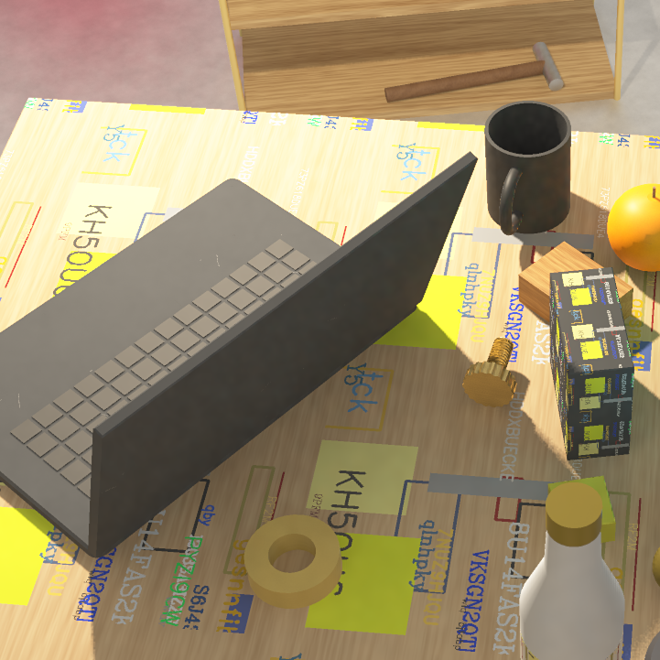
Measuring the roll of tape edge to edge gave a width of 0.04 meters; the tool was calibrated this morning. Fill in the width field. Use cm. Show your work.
True size ≈ 4.0 cm (as stated)
So the width is 4.0 cm.
